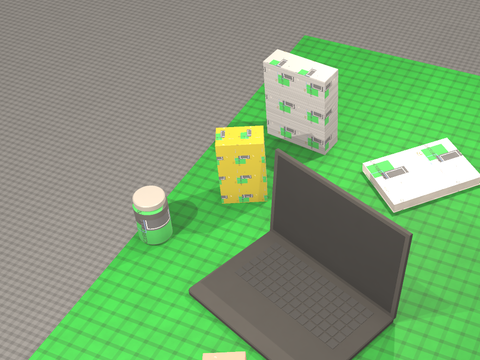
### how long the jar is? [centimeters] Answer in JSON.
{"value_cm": 12}

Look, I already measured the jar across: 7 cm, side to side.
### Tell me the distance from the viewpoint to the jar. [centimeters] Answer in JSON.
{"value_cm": 166}

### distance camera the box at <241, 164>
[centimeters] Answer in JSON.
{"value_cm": 174}

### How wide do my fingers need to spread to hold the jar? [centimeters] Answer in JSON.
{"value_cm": 7}

